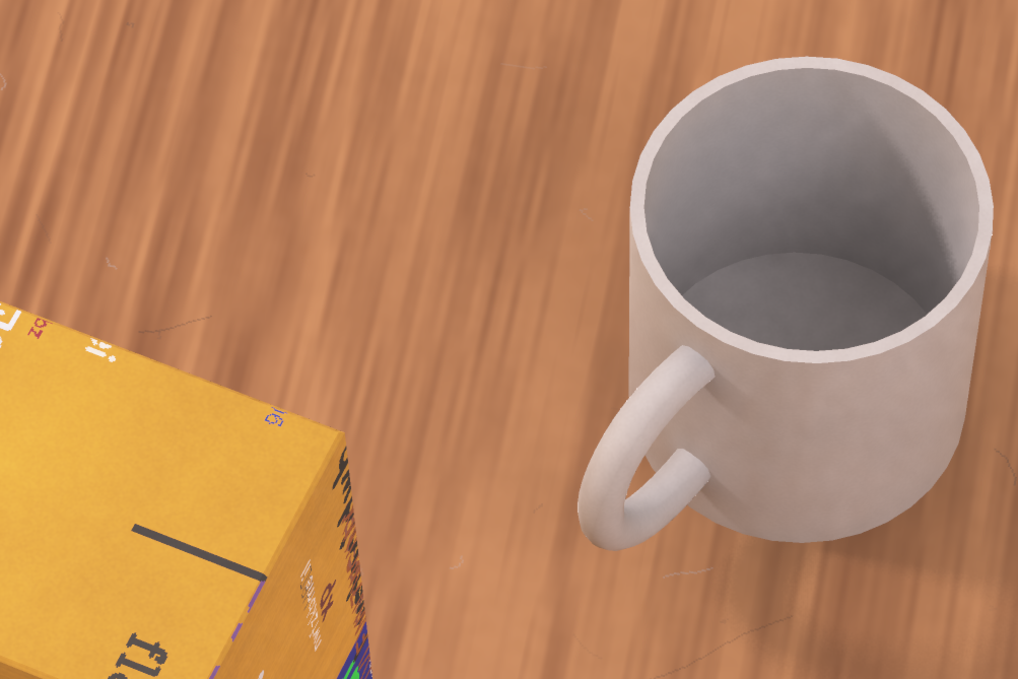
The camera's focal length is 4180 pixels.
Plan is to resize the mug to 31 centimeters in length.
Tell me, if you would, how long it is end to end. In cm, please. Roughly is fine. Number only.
11
